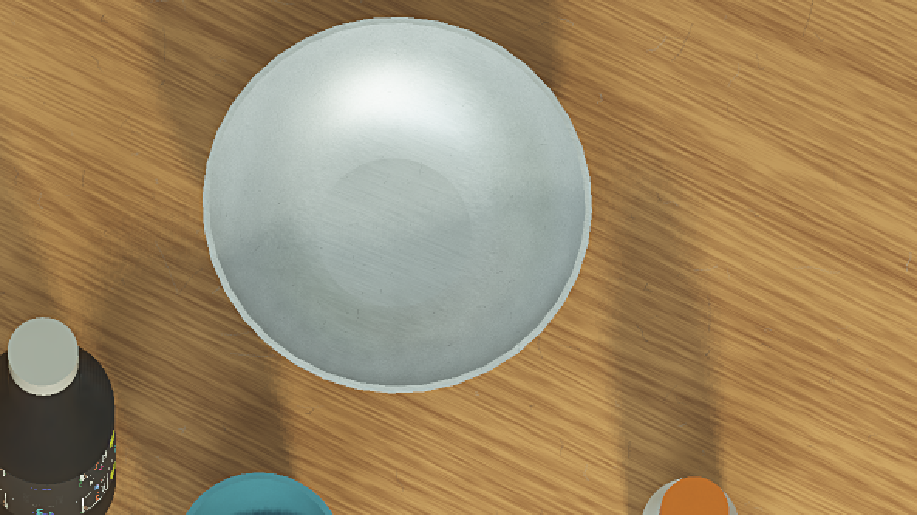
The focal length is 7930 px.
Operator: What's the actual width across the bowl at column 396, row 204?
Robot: 17 centimeters
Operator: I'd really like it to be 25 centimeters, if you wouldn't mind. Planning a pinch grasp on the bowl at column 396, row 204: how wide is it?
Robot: 17 centimeters
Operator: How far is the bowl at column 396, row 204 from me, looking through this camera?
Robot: 361 centimeters
